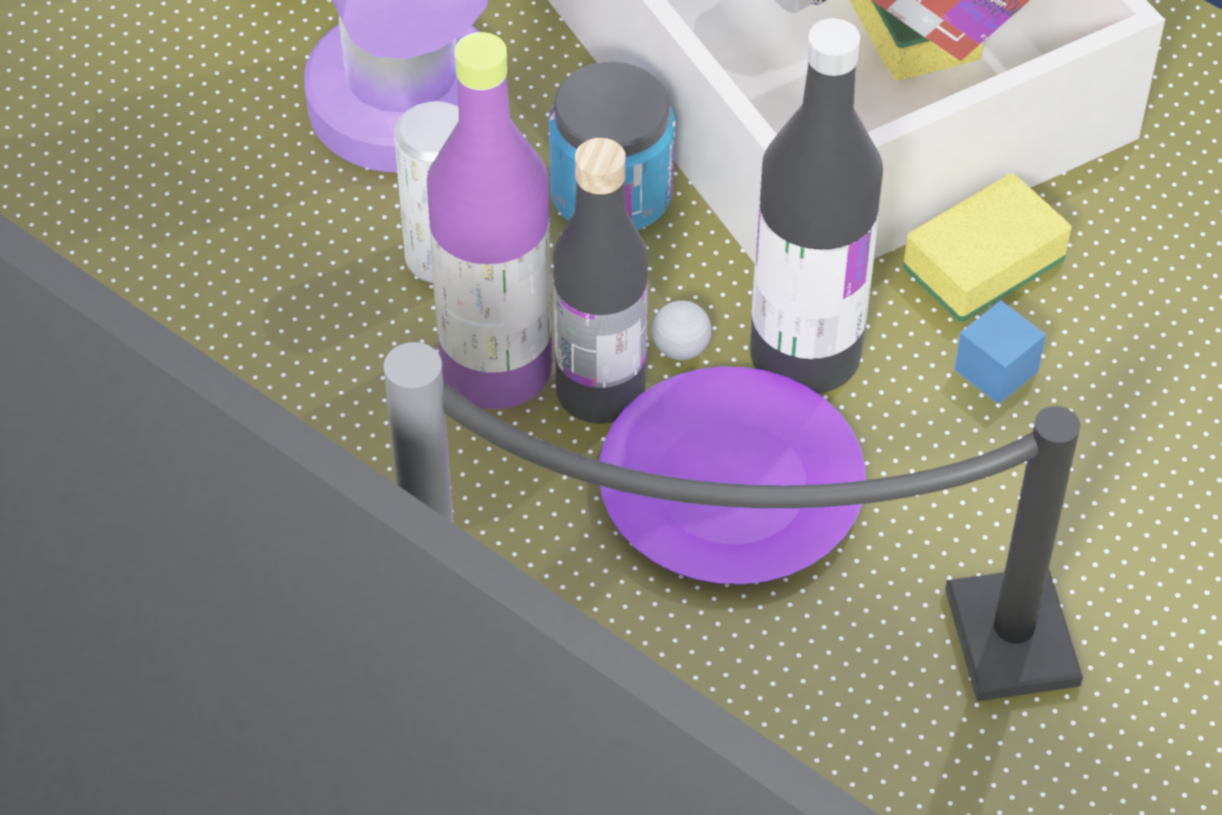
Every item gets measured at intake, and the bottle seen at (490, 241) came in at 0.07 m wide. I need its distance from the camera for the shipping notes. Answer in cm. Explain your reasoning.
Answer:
Actual span = 7.0 cm (given)
Endpoints: (429, 223), (548, 217)
Apparent span = √((548 - 429)² + (223 - 217)²) = 119 px
Focal length ≈ 2840 px
Distance = focal length × actual span / apparent span = 2840 × 7.0 / 119 = 167.1 cm
